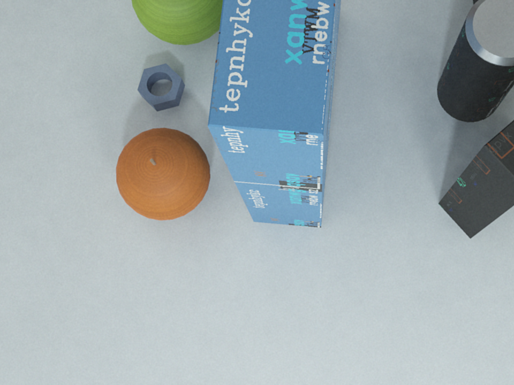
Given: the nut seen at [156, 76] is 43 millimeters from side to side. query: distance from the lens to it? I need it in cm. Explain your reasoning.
Real size = 4.3 cm (given)
Endpoints: (144, 70), (178, 104)
Size in the image = sqrt((178 - 144)**2 + (104 - 70)**2) = 48 px
Focal length ~ 770 px
Distance = focal length * real size / size in the image = 770 * 4.3 / 48 = 69.0 cm
